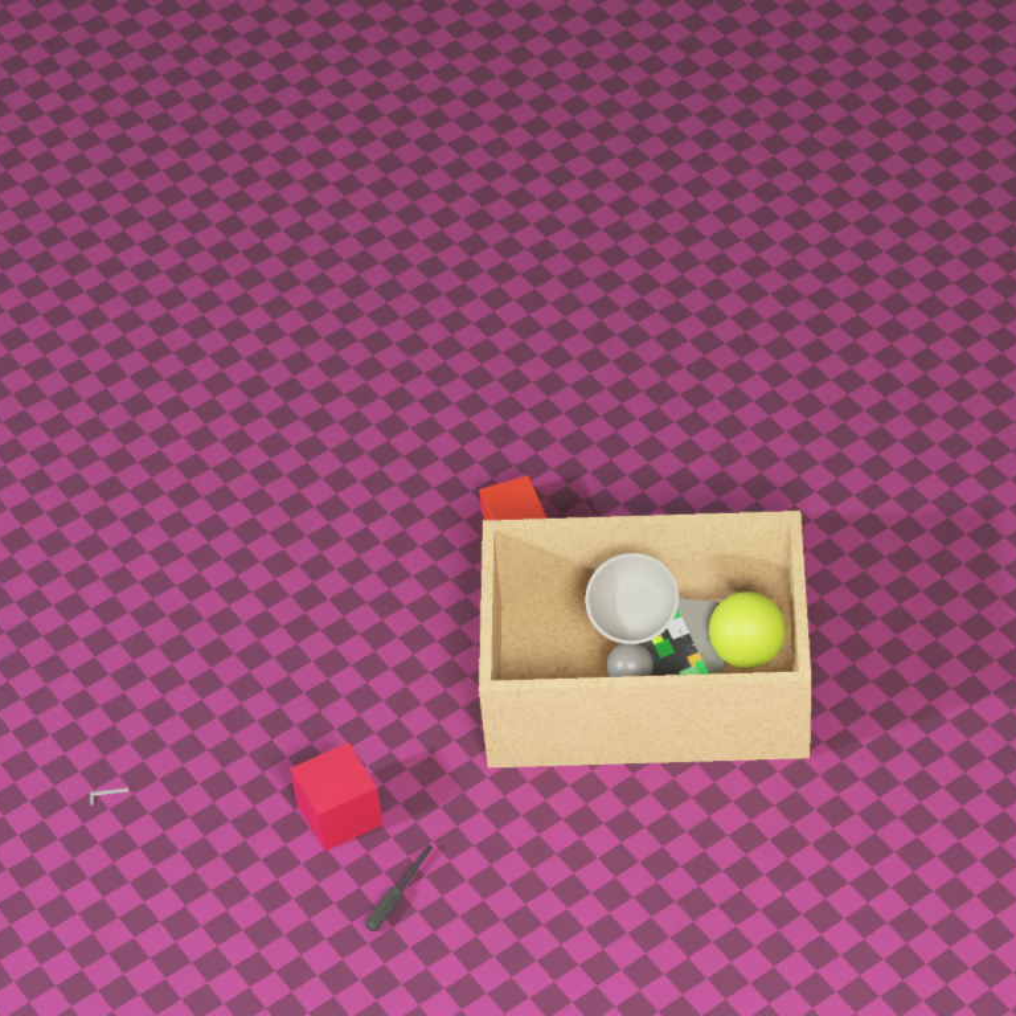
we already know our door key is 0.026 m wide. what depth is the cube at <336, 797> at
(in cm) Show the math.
Real size: about 6.9 cm
Endpoints: (302, 812), (370, 780)
Size in the image = sqrt((370 - 302)^2 + (812 - 780)^2) = 75 px
Focal length: about 3100 px
Depth = focal length * real size / size in the image = 3100 * 6.9 / 75 = 285.2 cm
